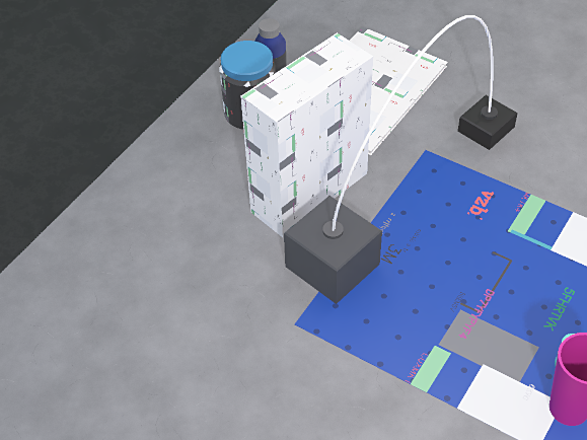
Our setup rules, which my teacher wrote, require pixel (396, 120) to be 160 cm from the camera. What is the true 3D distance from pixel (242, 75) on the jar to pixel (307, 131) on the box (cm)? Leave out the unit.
19.9
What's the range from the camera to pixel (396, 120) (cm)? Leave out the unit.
145.8
